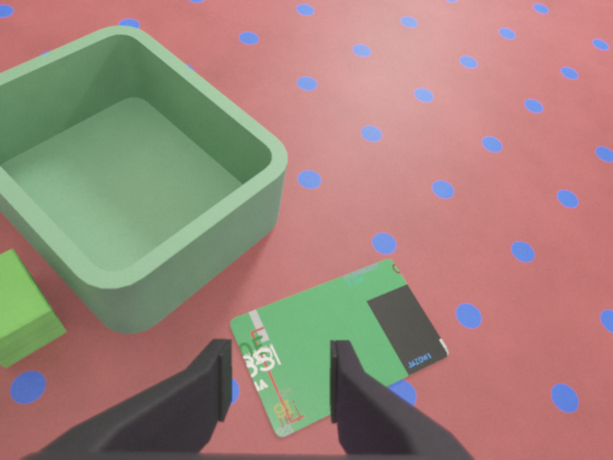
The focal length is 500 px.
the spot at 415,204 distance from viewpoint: 271 mm.
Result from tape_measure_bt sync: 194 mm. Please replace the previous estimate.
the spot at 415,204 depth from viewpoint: 194 mm.
